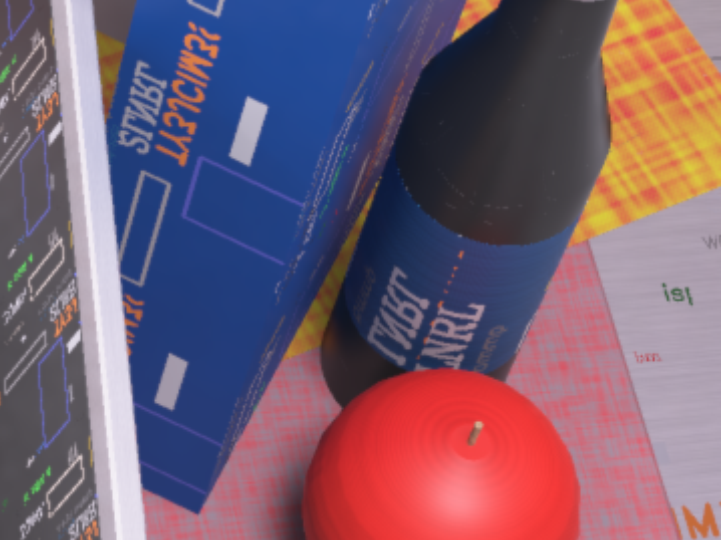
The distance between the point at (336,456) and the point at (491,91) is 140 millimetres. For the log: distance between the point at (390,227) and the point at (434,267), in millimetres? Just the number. 21
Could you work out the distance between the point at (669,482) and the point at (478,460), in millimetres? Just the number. 1342
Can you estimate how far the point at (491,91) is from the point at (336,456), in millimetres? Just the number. 140
